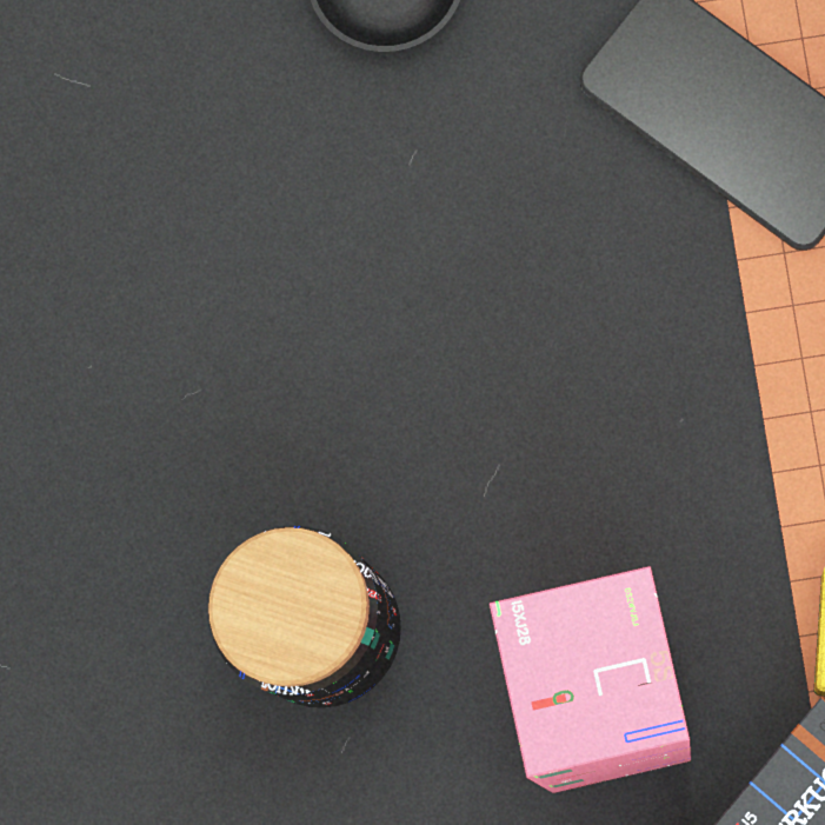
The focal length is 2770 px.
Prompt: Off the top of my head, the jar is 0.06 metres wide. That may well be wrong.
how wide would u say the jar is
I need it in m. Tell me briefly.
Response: Looks like 0.08 metres.

